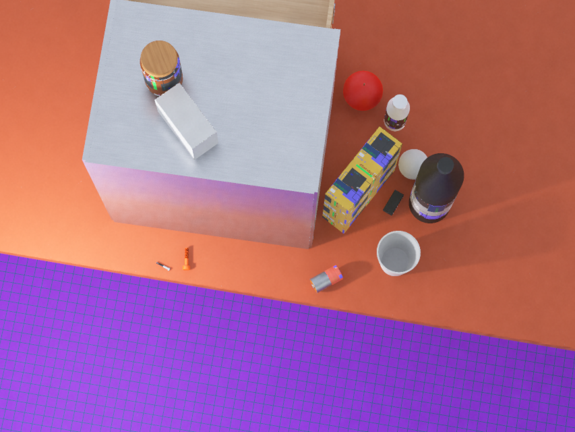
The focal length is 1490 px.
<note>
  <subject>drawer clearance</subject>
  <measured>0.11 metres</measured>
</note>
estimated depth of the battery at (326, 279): 3.05 metres
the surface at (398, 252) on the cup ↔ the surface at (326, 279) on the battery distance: 0.16 metres
